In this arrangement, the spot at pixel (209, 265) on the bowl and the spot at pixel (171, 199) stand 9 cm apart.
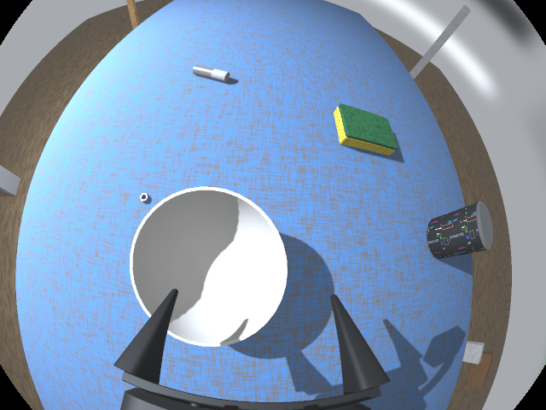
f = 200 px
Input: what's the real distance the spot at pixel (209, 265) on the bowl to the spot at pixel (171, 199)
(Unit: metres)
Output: 0.09 m
